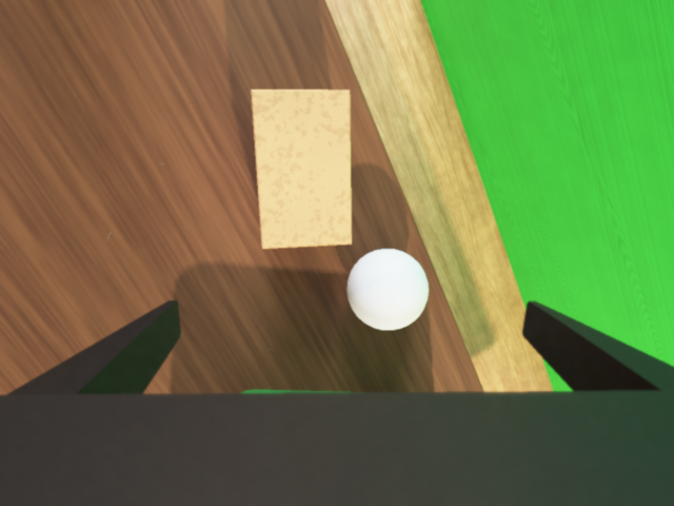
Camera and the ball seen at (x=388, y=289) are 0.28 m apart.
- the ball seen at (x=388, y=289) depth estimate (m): 0.28
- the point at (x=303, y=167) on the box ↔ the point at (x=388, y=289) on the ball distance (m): 0.11
